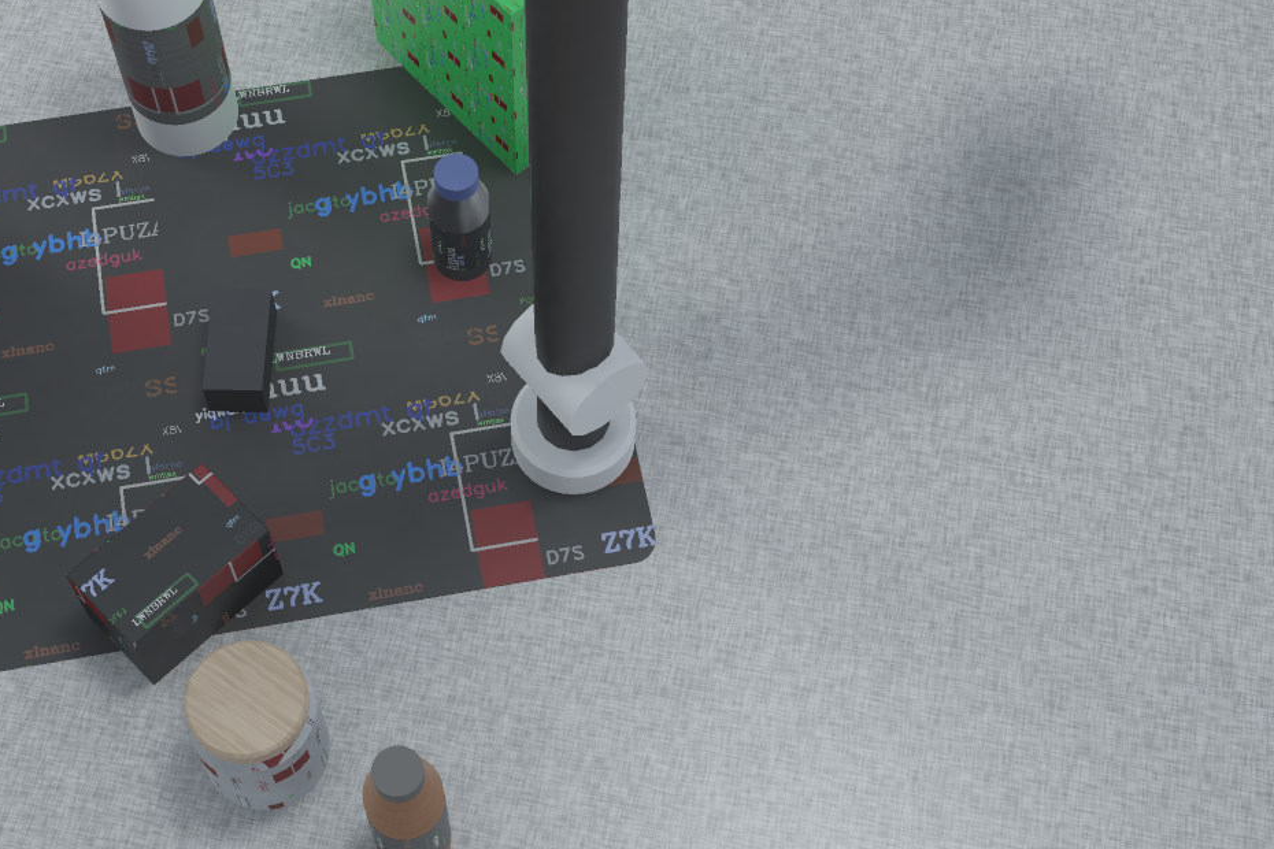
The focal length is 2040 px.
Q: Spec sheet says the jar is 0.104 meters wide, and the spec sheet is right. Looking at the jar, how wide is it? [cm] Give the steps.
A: True span = 10.4 cm (given)
So the width is 10.4 cm.
